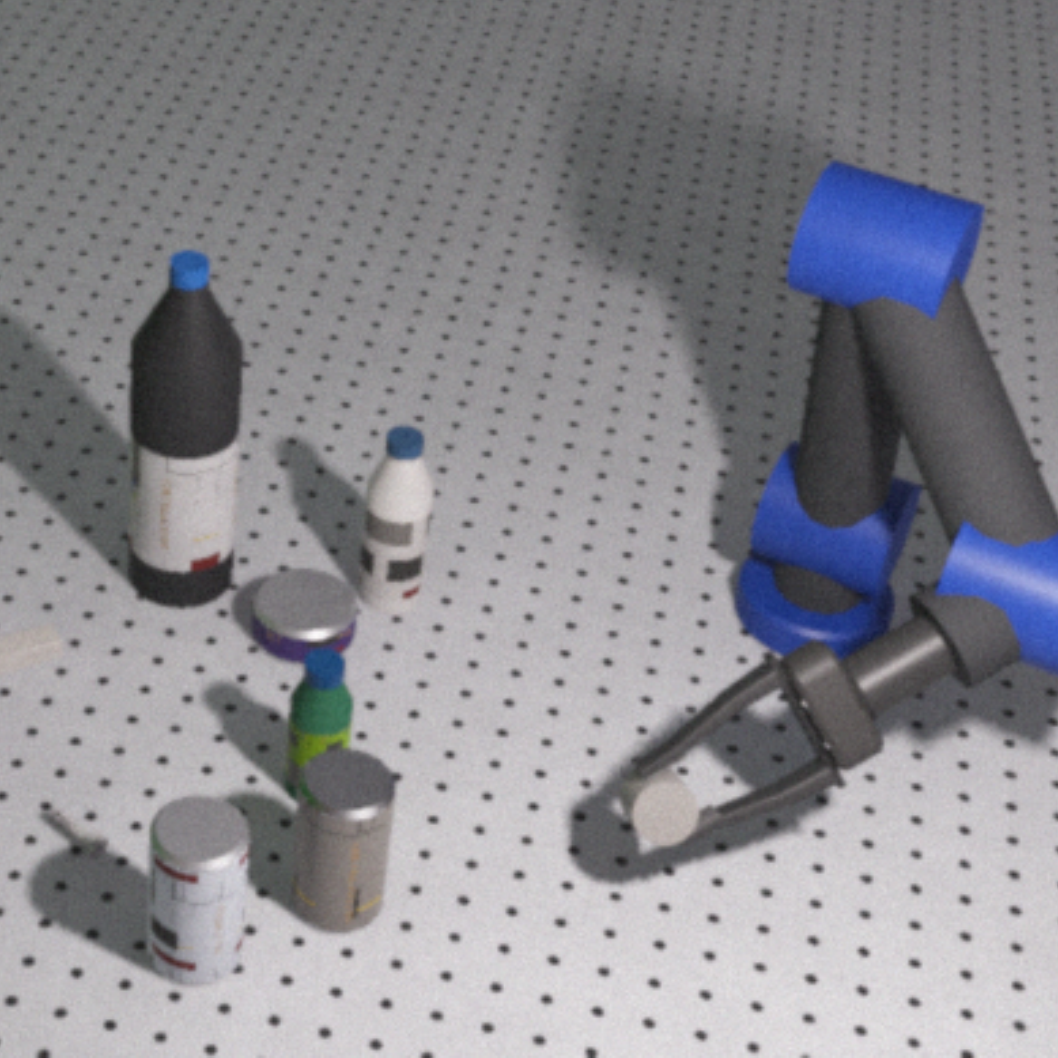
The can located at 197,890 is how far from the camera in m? roughly 1.41 meters
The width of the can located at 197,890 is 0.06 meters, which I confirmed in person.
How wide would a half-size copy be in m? 0.03 meters
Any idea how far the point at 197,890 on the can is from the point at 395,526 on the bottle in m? roughly 0.4 meters
